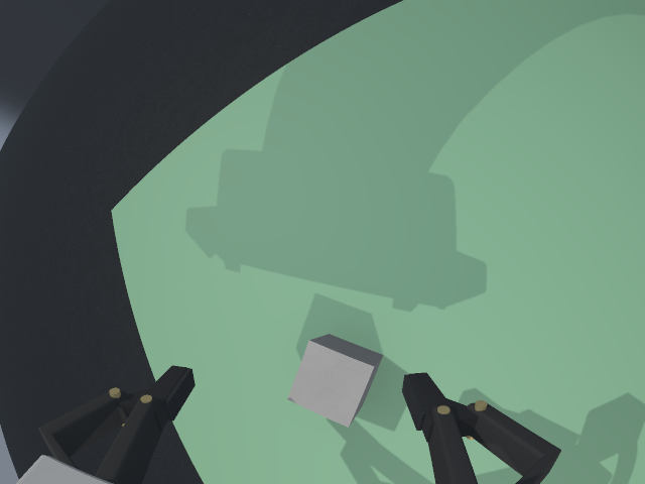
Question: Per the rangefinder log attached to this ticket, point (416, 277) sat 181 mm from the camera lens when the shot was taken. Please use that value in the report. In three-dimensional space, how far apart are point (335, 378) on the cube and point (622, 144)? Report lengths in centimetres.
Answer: around 25.2 cm

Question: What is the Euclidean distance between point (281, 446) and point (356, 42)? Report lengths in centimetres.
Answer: around 31.7 cm

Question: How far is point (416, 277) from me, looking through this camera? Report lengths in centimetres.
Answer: 18.1 cm

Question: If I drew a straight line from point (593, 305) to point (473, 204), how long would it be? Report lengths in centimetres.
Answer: around 10.3 cm

